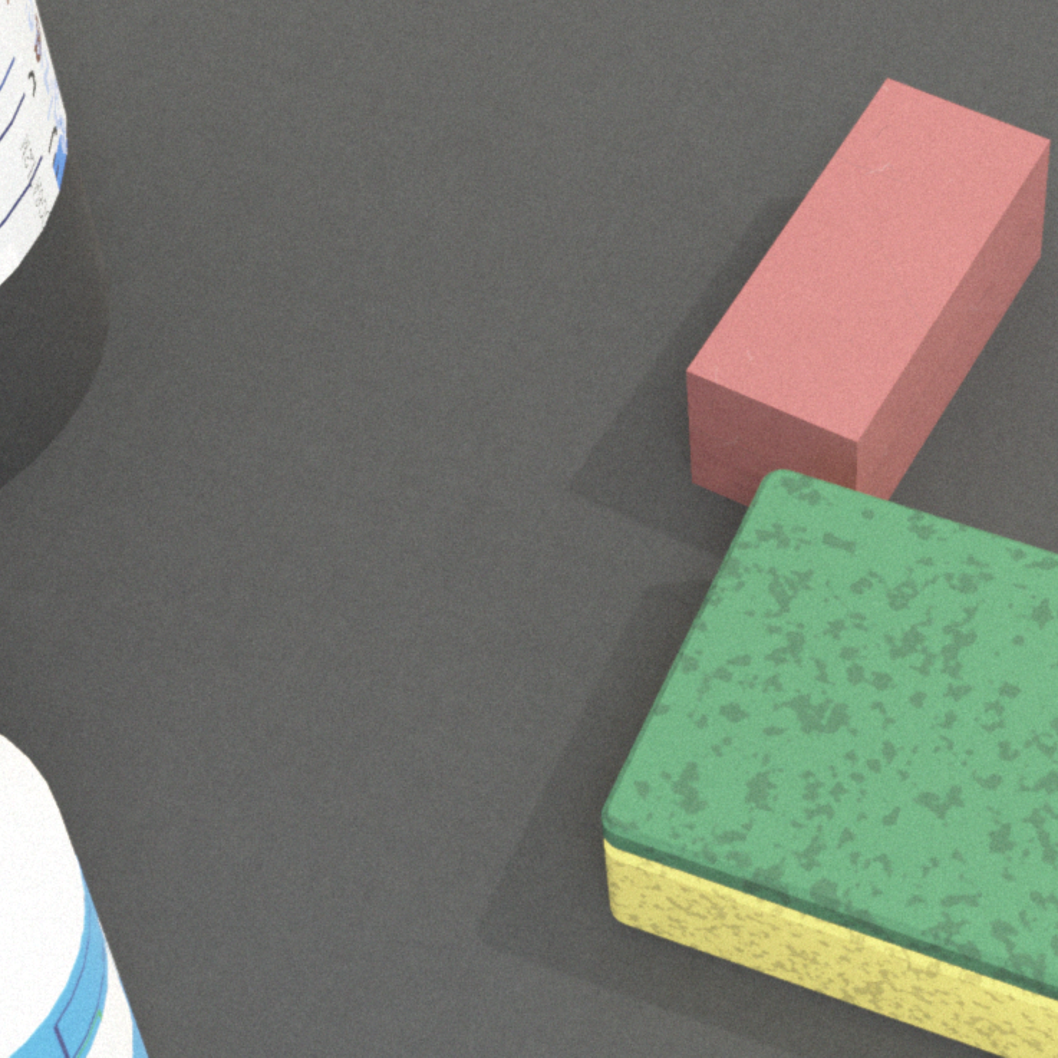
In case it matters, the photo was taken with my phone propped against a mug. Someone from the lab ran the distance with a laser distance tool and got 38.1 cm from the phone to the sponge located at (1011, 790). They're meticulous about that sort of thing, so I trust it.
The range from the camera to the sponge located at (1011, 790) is 38.1 cm.
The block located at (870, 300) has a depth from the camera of 42.4 cm.
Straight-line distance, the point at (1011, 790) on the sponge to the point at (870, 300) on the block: 7.3 cm.
